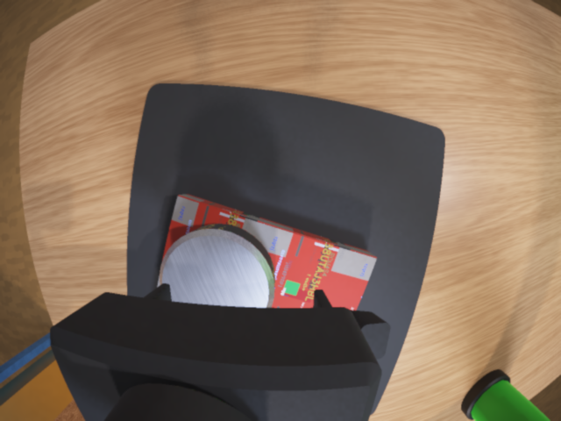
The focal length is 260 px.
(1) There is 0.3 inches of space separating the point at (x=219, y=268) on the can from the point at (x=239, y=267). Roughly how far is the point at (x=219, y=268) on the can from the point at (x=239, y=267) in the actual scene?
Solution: 0.3 inches
